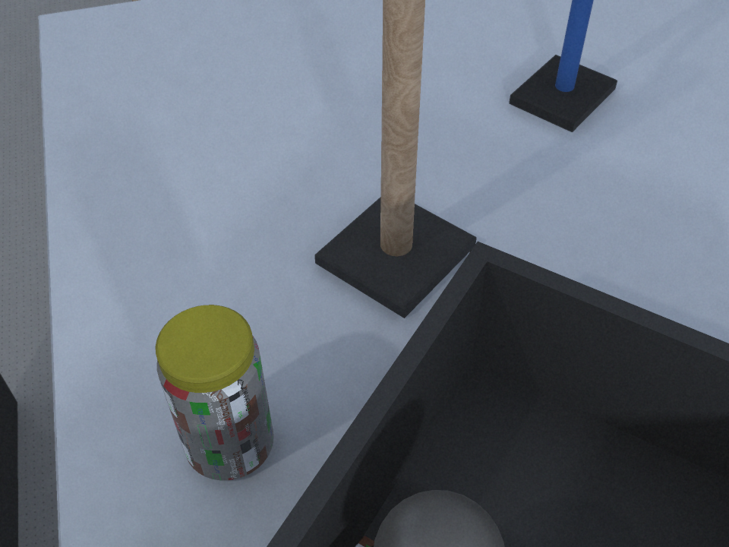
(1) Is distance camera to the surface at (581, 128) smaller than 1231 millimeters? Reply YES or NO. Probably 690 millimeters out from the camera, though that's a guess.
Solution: YES
